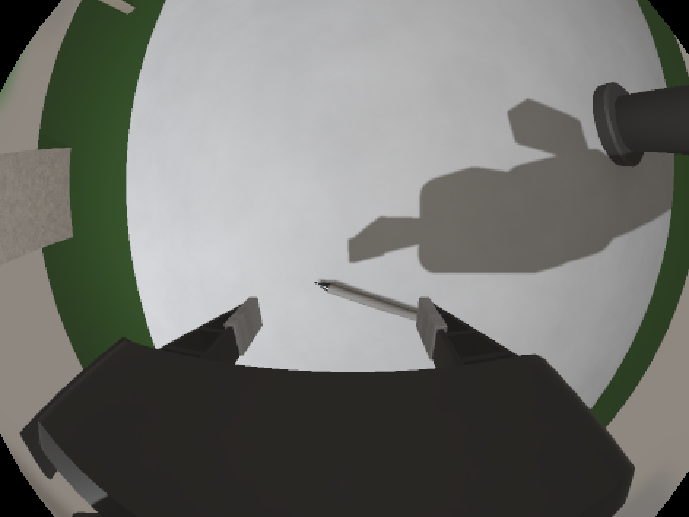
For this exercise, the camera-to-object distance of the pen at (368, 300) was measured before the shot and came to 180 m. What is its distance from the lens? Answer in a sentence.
Roughly 180mm. The 180 m figure must have the wrong number or unit.
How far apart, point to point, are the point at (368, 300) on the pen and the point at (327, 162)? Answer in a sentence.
I'd say 103mm.
